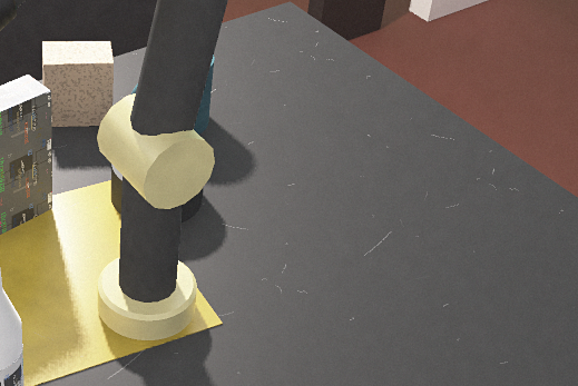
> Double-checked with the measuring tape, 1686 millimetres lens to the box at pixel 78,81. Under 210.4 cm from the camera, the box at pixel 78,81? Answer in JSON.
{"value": true}
